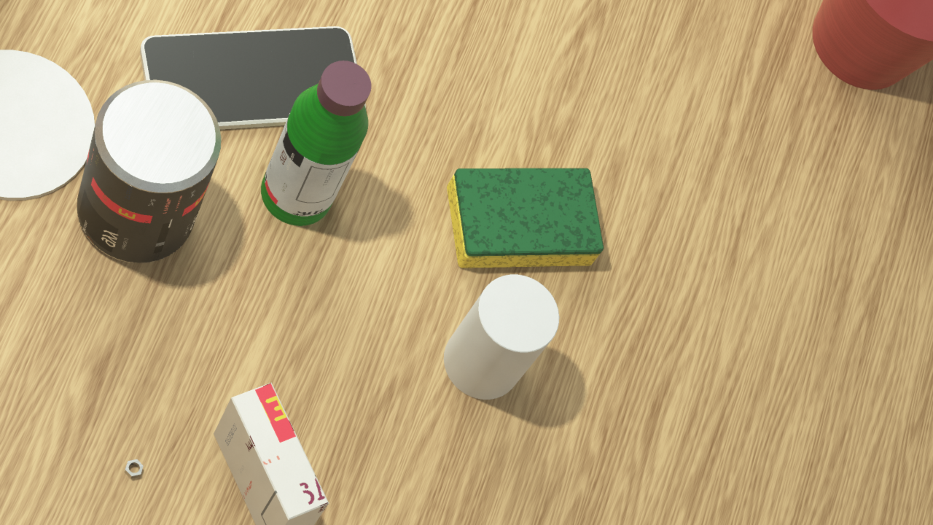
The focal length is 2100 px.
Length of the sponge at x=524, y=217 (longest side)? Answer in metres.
0.1 m

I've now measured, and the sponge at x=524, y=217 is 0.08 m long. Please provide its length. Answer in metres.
0.08 m

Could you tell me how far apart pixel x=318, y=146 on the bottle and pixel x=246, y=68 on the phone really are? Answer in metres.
0.12 m

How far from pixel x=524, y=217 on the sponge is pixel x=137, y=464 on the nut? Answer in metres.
0.25 m

